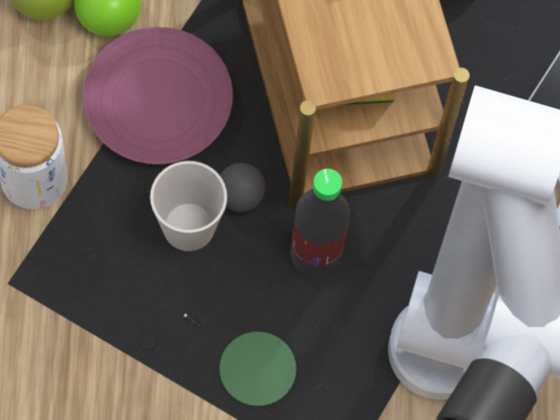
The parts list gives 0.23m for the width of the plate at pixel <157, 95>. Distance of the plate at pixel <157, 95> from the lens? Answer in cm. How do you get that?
Real size ≈ 23.0 cm (your figure)
Endpoints: (83, 95), (232, 95)
Apparent size = 232 - 83 = 149 px
Focal length ≈ 2130 px
Depth = focal length · real size / apparent size = 2130 · 23.0 / 149 = 328.8 cm
